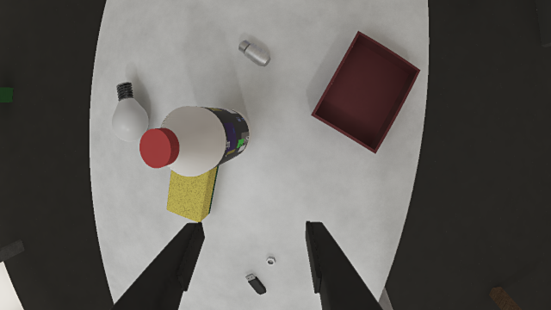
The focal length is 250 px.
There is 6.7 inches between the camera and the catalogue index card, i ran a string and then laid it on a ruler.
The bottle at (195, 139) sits 8 inches from the camera.
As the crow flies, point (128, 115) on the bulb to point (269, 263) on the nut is 12 inches.
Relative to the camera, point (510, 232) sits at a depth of 42 inches.
